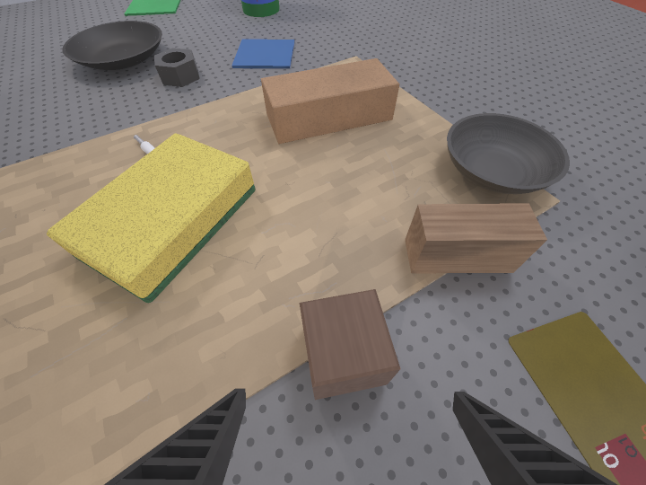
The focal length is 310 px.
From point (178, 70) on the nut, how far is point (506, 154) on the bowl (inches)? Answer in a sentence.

The vector from point (178, 70) on the nut to point (506, 154) on the bowl has a length of 12.7 in.

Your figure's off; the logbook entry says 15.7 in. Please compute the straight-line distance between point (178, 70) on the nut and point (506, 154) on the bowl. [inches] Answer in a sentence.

Measured point to point, point (178, 70) on the nut and point (506, 154) on the bowl are 15.7 in apart.

